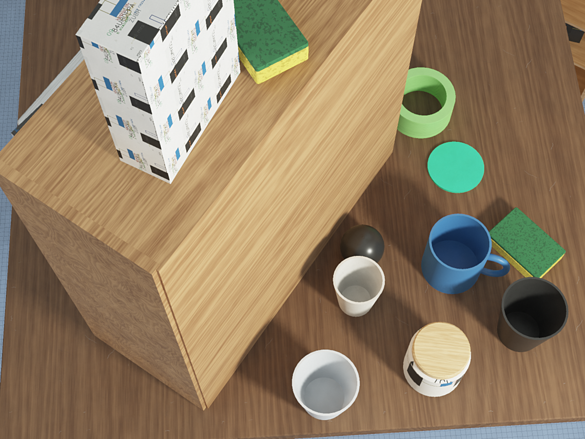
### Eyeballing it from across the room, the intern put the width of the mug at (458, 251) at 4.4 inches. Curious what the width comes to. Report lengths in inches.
The mug at (458, 251): about 4.5 inches.

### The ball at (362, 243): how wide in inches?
Maybe 2.5 inches.

